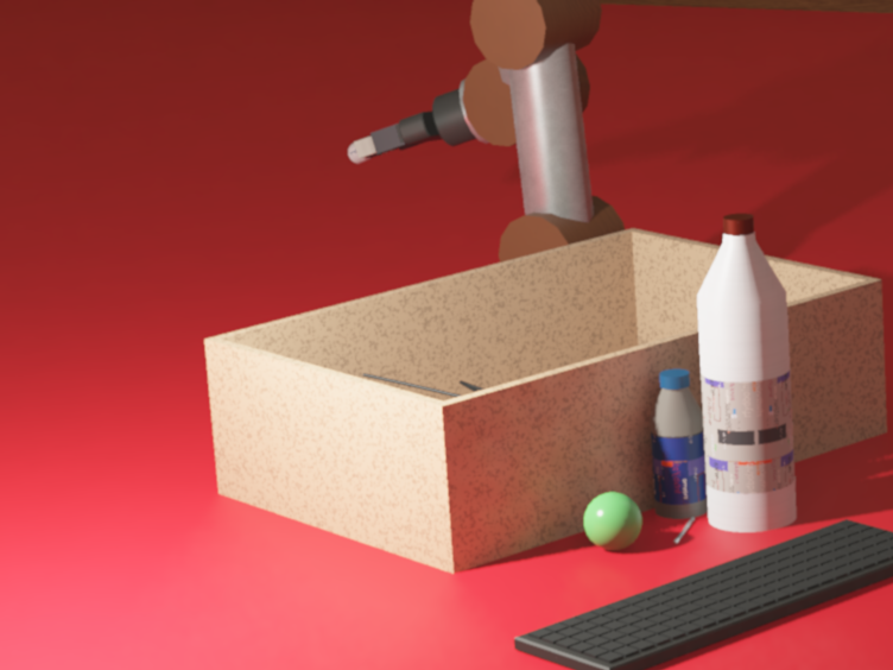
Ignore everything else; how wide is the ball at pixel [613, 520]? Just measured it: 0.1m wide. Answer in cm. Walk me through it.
Physical size = 10.0 cm, as given
Answer: 10.0 cm
